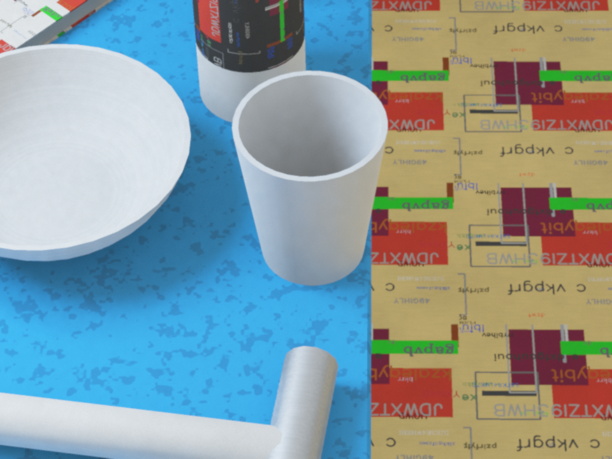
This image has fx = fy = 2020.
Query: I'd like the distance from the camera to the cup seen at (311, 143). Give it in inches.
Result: 41 inches, roughly.
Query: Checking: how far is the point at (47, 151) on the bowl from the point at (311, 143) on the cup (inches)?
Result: I get 6 inches.
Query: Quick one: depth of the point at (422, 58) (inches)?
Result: Estimated at 81 inches.
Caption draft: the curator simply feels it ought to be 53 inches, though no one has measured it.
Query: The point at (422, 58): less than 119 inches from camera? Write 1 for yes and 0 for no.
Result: 1
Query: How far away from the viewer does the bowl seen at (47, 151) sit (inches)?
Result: Looks like 44 inches.
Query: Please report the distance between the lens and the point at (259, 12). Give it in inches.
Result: The depth is 42 inches.
